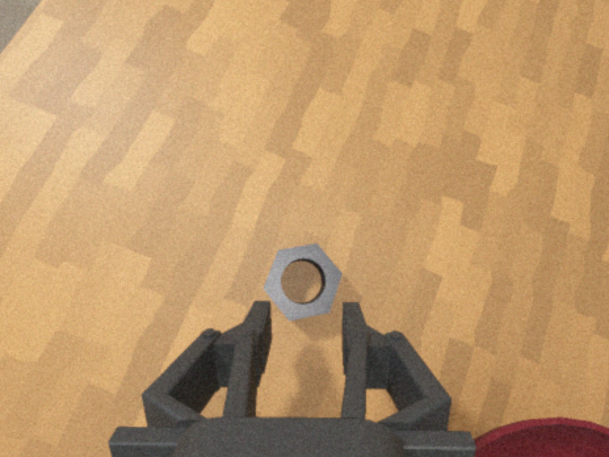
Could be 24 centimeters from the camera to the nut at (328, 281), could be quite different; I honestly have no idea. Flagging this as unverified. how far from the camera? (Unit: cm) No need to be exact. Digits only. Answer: 20
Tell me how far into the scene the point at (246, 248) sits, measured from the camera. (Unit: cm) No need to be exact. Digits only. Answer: 22
